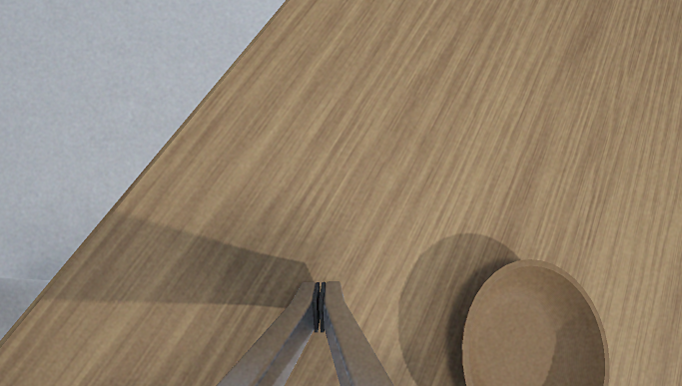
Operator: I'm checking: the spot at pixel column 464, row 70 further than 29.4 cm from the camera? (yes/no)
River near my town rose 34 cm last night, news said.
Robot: no
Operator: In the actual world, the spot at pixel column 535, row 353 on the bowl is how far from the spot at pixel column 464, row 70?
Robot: 15.2 cm
